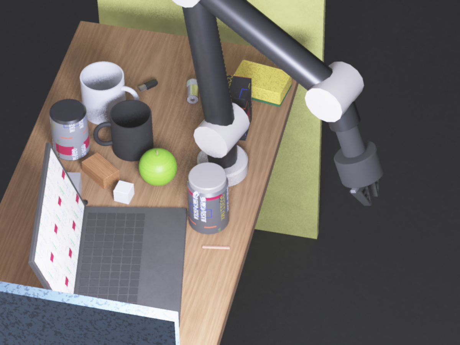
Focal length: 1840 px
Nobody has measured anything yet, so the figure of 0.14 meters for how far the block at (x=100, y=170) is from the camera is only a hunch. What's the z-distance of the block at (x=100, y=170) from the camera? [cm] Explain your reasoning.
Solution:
True size ≈ 4.7 cm
Edge pixels: (93, 179), (108, 161)
Apparent size = √((108 − 93)² + (179 − 161)²) = 23 px
Distance from the camera = focal length × true size ÷ apparent size = 1840 × 4.7 ÷ 23 = 376.0 cm
